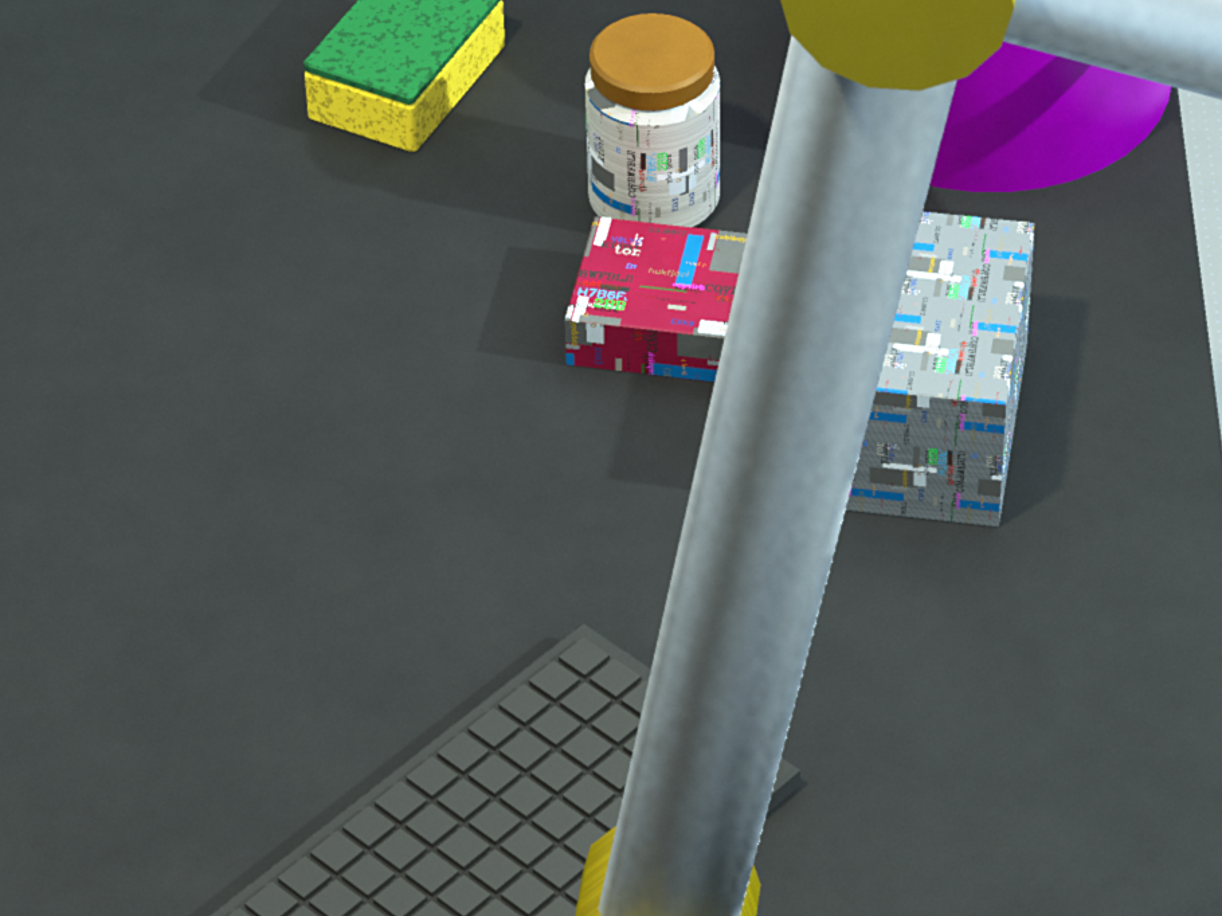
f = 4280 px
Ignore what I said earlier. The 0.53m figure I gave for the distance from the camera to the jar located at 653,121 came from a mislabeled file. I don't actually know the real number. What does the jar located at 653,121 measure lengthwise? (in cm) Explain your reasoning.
Distance ≈ 209.7 cm
Opposite edges: (652, 14), (652, 222)
Size in pixels = 222 - 14 = 208 px
Real size = distance * size in pixels / focal length = 209.7 * 208 / 4280 = 10.2 cm
